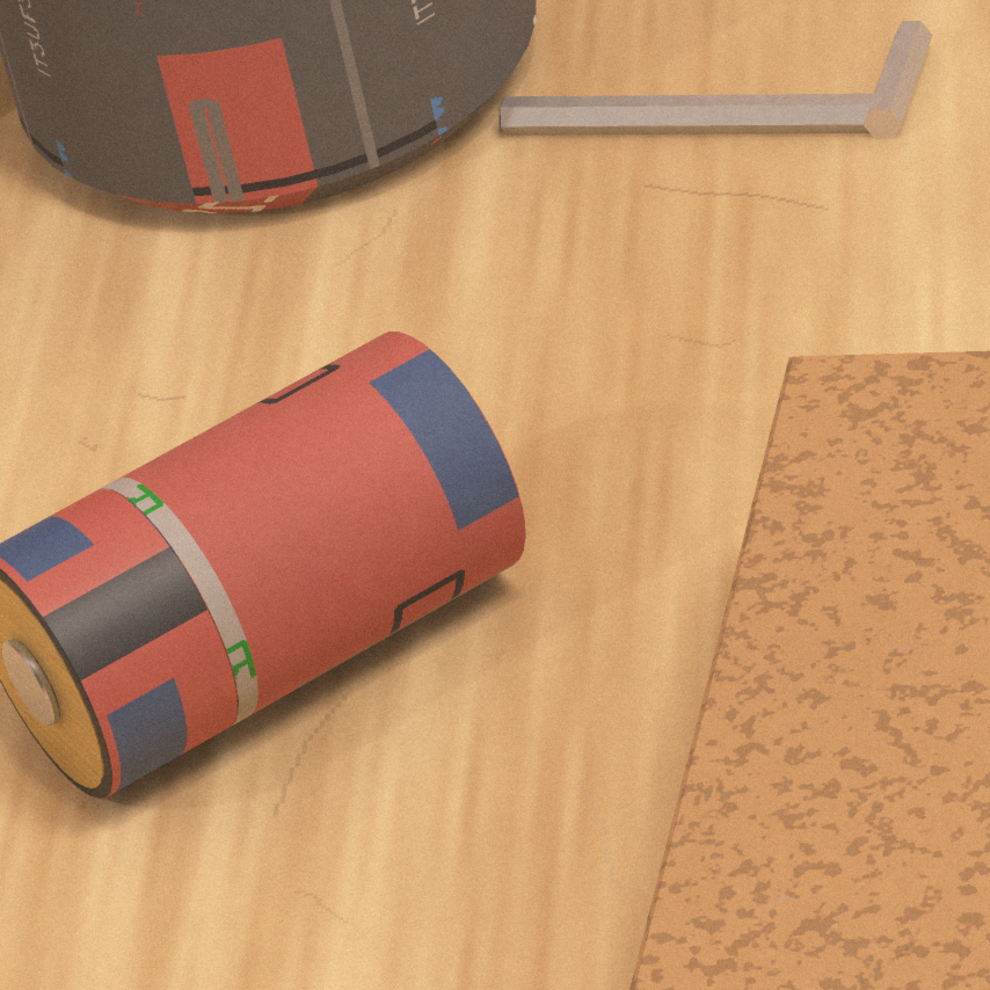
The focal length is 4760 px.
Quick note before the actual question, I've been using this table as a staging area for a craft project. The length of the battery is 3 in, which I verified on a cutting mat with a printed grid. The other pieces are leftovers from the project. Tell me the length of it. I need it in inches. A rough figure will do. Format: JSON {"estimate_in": 3}
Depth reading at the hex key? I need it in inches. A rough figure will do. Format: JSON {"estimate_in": 29}
